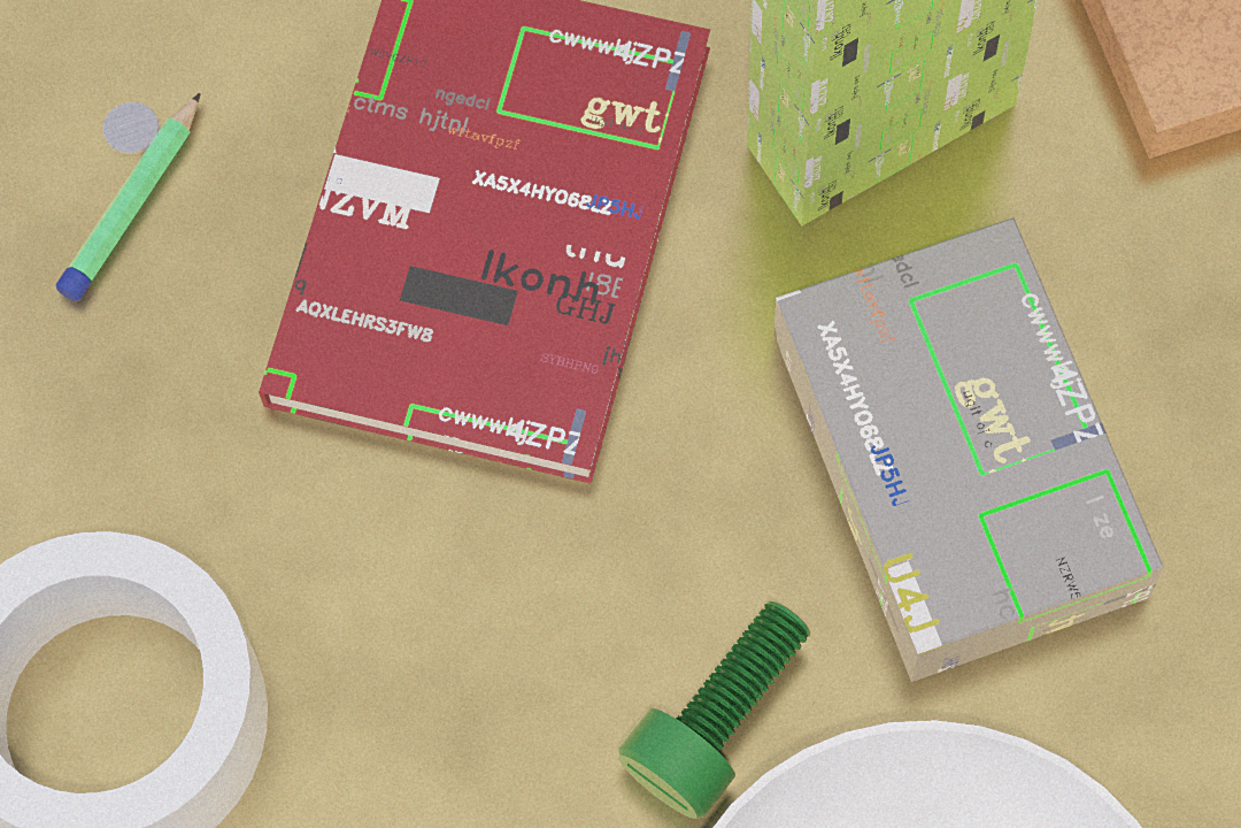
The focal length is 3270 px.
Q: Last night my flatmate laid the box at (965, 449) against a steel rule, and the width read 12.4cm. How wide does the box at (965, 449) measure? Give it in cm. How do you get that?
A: Real size = 12.4 cm (your figure)
No estimate is needed, so the answer is 12.4 cm.
